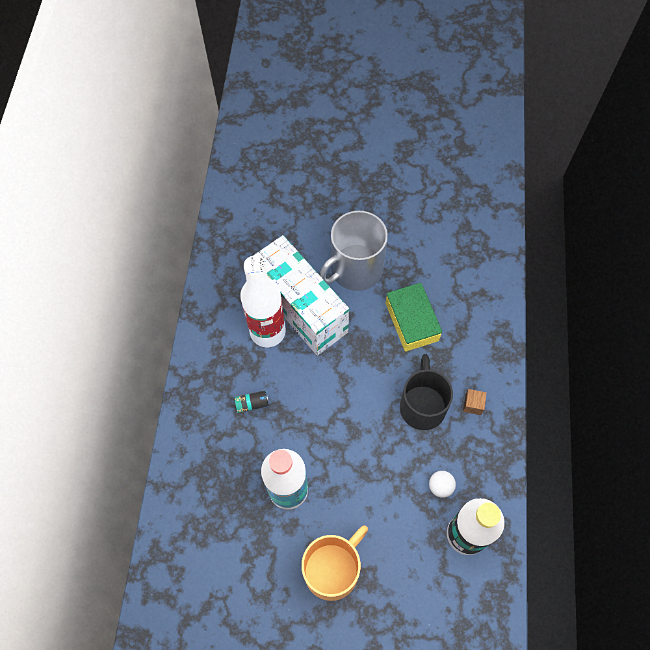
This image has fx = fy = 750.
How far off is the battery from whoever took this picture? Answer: 118.1 centimeters
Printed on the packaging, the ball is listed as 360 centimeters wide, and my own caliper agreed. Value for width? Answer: It looks closer to 3.8 centimeters, so I'd double-check that 360 centimeters.
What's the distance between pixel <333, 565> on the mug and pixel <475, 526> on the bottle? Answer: 23.7 centimeters
